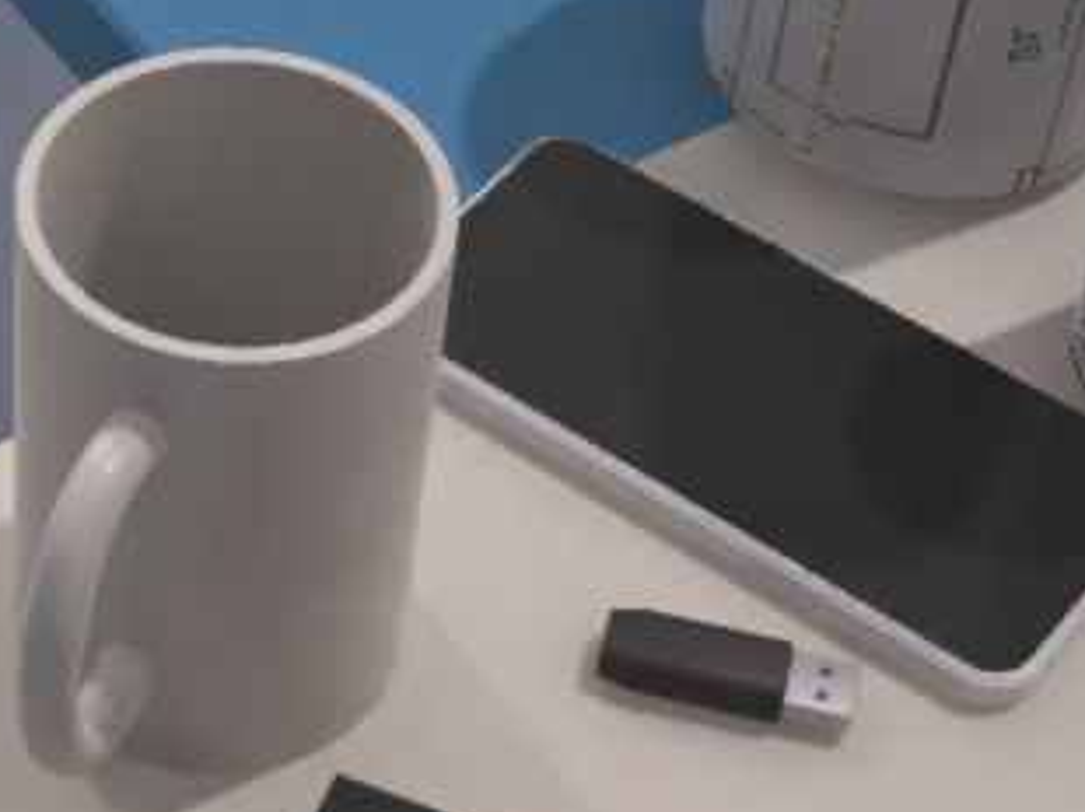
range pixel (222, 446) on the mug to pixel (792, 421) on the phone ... 15.4 cm
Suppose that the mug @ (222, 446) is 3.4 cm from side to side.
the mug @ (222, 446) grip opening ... 3.4 cm
